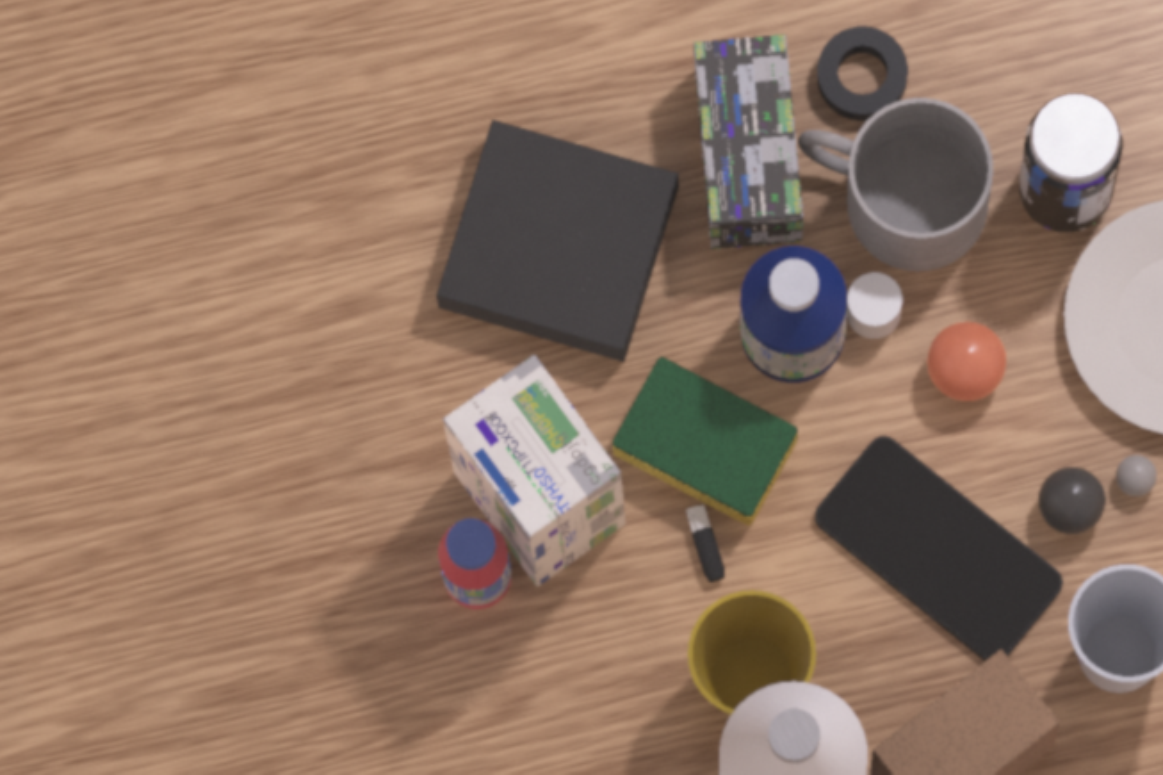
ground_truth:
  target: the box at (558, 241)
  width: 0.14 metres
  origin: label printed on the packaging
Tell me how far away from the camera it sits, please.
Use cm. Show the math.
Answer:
Real span ≈ 14.0 cm, as given
Endpoints: (464, 213), (652, 268)
Span in the image = √((652 − 464)² + (268 − 213)²) = 196 px
Focal length ≈ 6900 px
Distance = focal length × real span ÷ span in the image = 6900 × 14.0 ÷ 196 = 492.9 cm
